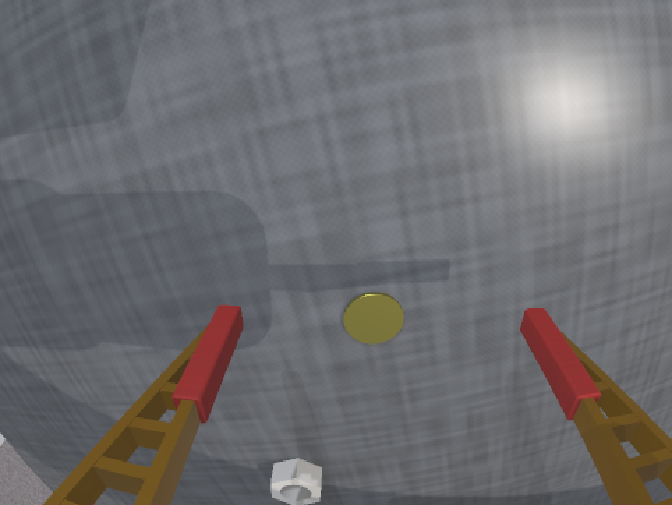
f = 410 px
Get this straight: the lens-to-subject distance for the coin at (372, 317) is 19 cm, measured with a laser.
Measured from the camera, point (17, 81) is 14 cm away.
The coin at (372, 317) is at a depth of 19 cm.
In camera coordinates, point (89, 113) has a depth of 15 cm.
